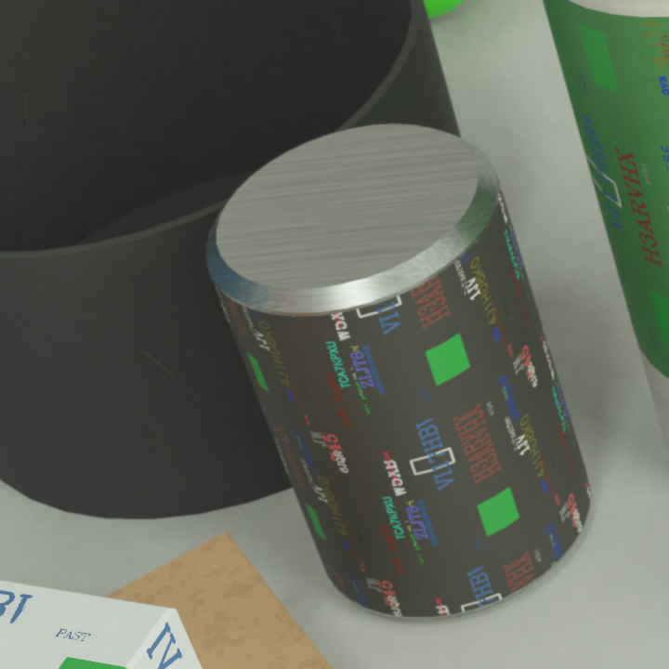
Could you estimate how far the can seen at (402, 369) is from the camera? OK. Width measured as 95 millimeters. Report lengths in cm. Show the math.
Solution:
Physical span = 9.5 cm (from the question)
Edges: (267, 418), (542, 327)
Span in pixels = √((542 - 267)² + (418 - 327)²) = 290 px
Focal length ≈ 2770 px
Depth = focal length · physical span / span in pixels = 2770 · 9.5 / 290 = 90.7 cm
